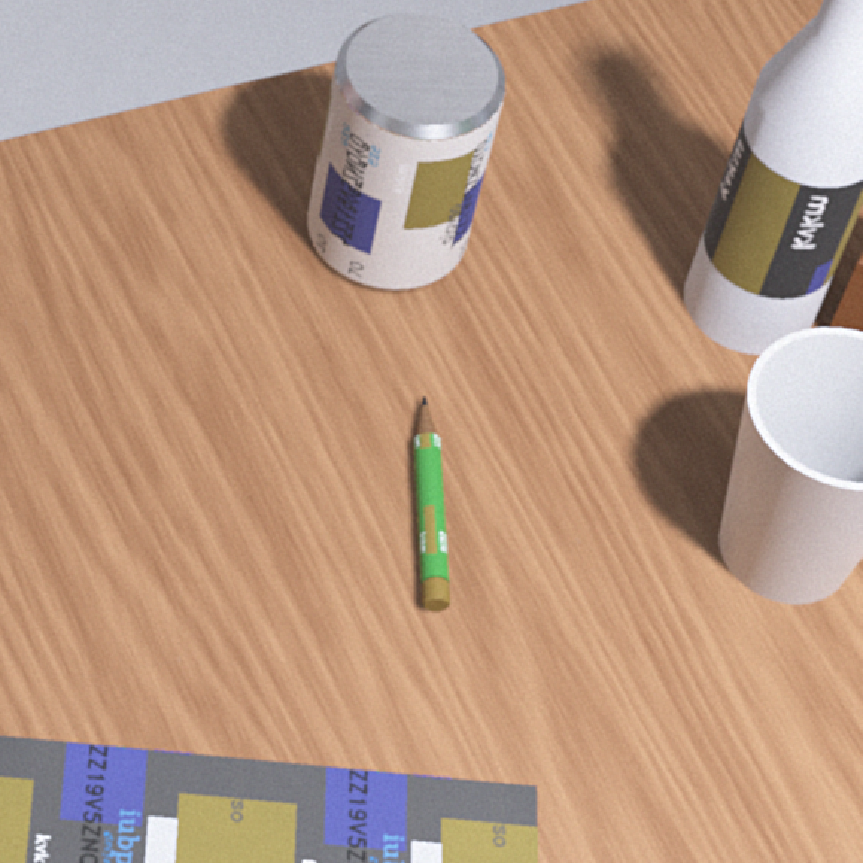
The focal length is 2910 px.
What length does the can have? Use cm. about 12.6 cm
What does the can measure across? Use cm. about 7.1 cm
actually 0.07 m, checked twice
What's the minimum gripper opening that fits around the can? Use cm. 7 cm
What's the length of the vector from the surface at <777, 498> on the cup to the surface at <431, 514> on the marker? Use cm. about 14.4 cm
